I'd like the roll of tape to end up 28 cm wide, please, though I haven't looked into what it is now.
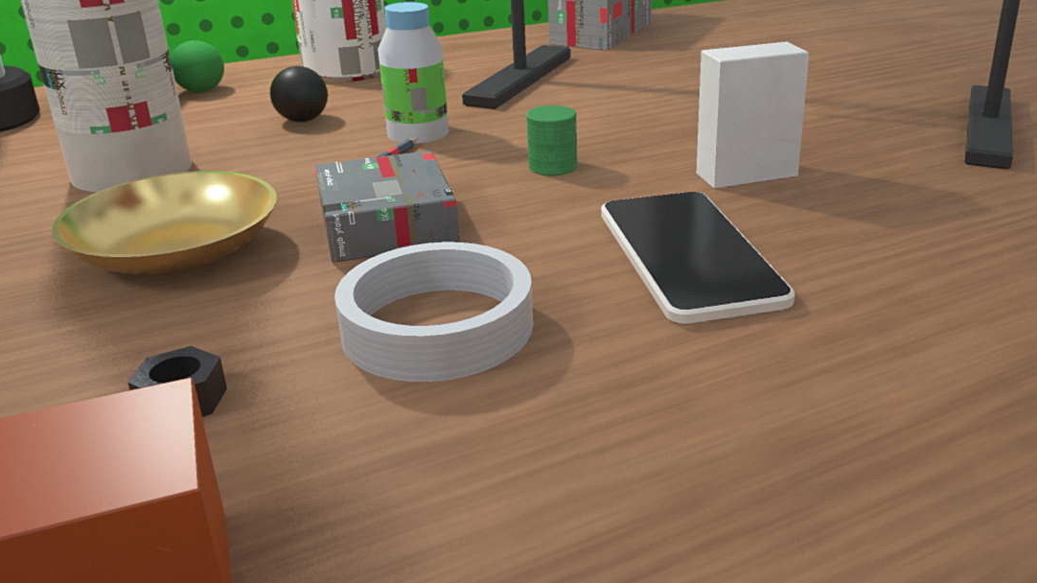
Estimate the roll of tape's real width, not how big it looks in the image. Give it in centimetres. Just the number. 8.7
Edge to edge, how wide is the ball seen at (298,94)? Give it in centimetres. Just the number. 4.2
